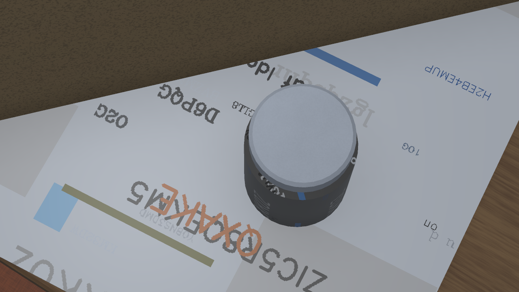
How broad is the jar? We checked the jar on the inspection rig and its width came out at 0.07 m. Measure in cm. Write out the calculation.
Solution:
Real size ≈ 7.0 cm (from the question)
So the width is 7.0 cm.
